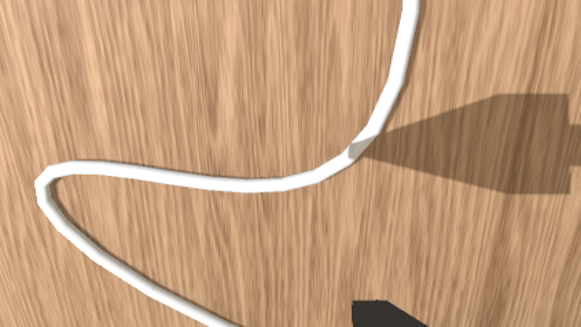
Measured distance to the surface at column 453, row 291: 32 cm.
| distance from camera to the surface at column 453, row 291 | 32 cm |
